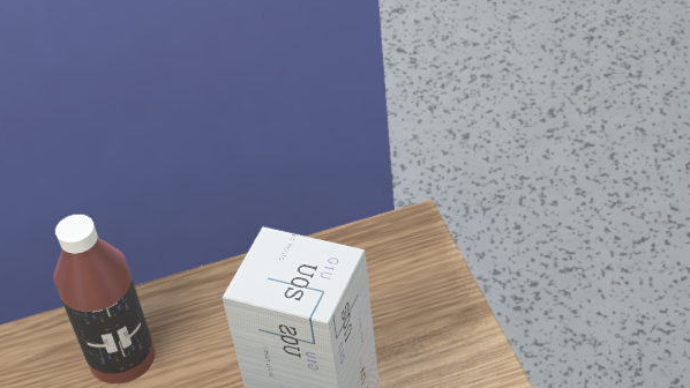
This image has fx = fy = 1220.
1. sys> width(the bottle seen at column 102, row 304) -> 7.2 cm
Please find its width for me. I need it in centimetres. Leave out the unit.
7.2
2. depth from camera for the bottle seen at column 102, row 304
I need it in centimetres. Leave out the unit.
123.7
